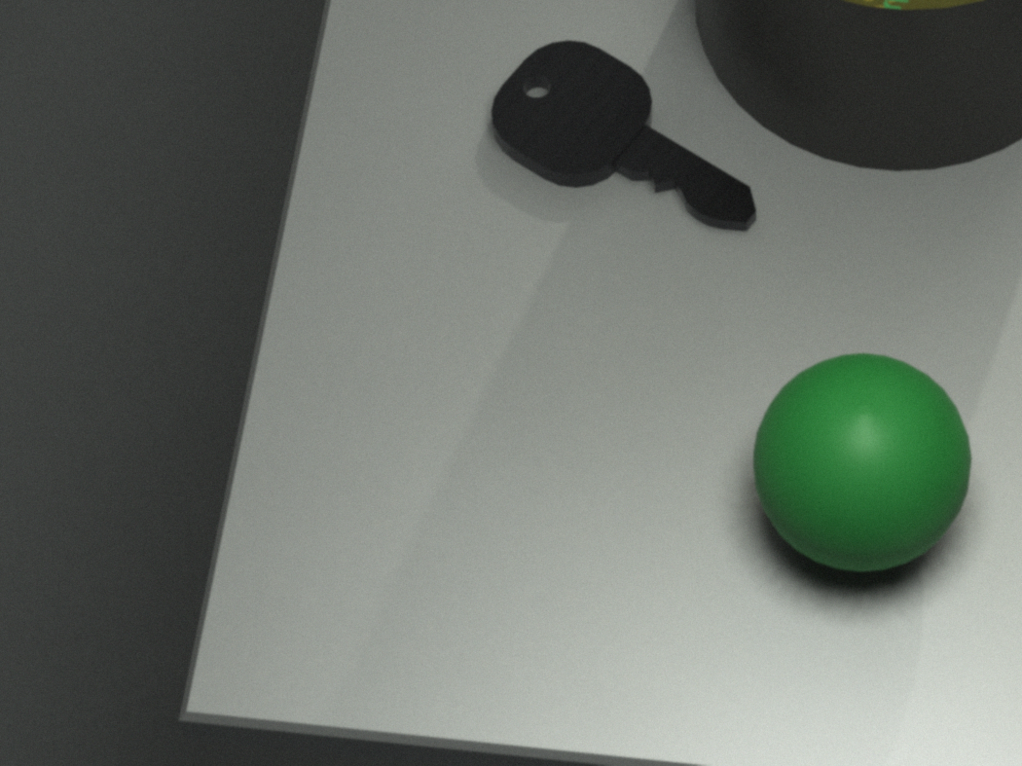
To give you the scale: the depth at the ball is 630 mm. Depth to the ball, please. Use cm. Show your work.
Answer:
Distance ≈ 63.0 cm (given)
No estimate is needed, so the answer is 63.0 cm.
